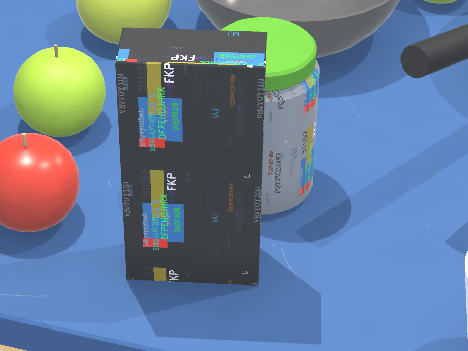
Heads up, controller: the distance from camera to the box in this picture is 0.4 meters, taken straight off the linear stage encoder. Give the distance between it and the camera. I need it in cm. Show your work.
Distance from the camera = 40.0 cm (given)
Answer: 40.0 cm
